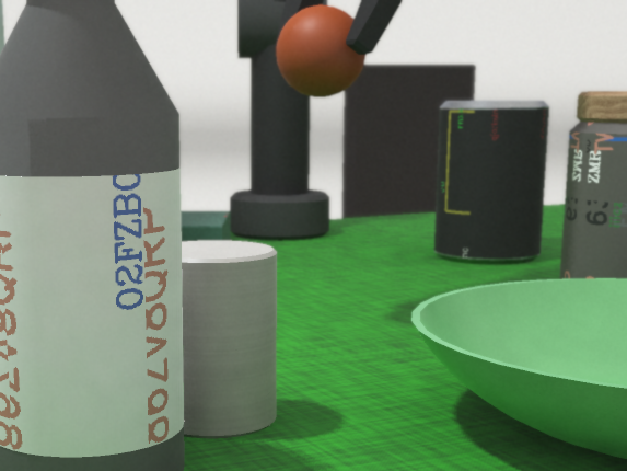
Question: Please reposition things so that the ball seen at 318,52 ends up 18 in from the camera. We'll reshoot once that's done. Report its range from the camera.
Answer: Around 19 in

